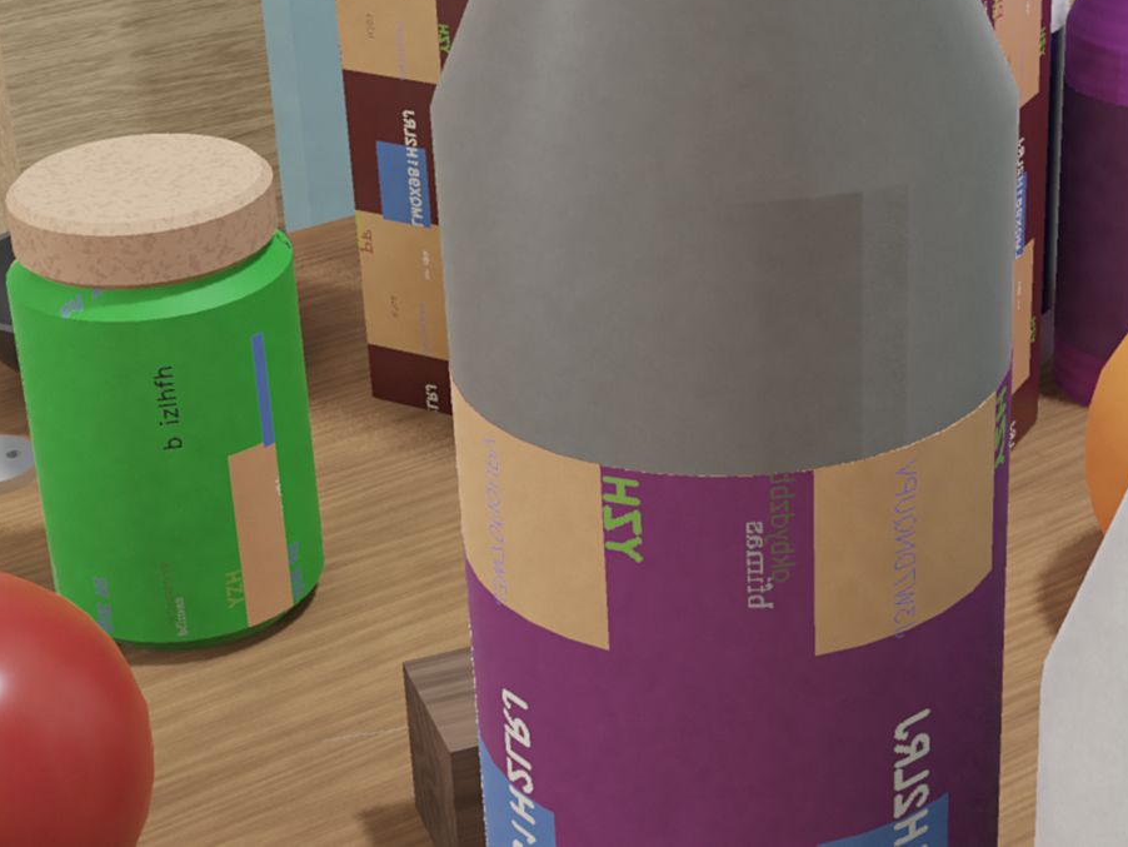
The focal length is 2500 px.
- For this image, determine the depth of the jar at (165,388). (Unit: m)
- Around 0.519 m.
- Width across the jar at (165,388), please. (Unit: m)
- Around 0.059 m across.
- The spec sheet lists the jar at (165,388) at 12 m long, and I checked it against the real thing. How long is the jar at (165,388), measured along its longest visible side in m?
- I think there's been a mix-up: it looks like 0.112 m, not 12 m.
